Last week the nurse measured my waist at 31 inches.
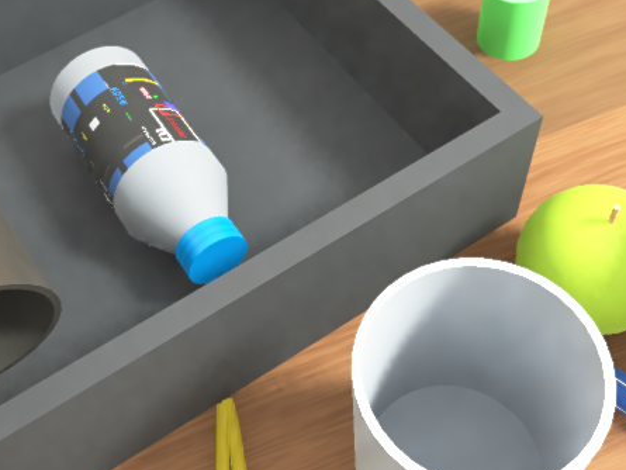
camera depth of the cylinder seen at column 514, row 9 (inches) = 17
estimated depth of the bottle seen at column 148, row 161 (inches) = 14.4
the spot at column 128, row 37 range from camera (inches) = 19.1
